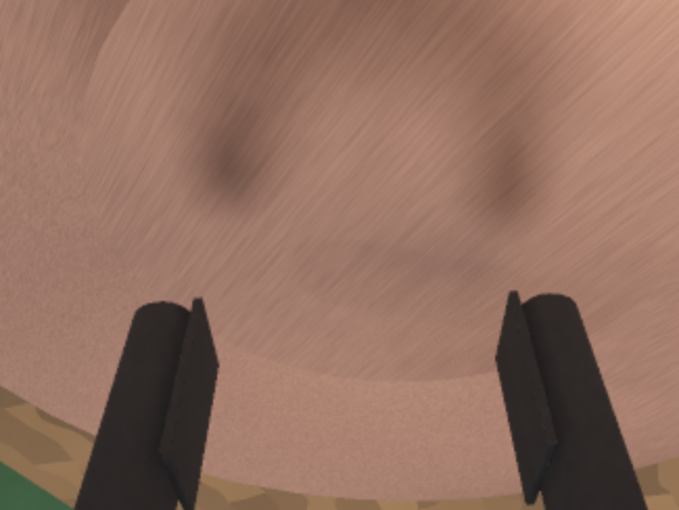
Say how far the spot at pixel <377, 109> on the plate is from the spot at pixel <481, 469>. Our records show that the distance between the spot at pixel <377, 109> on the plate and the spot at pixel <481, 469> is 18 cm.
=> 18 cm
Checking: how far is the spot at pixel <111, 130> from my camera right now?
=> 18.3 cm
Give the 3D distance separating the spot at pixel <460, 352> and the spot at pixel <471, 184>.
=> 8.3 cm
